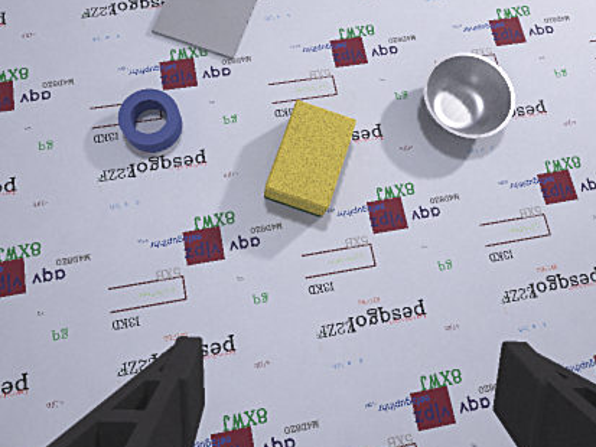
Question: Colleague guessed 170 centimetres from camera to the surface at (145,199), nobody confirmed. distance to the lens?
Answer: approximately 39.9 centimetres

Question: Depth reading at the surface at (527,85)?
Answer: approximately 46.2 centimetres

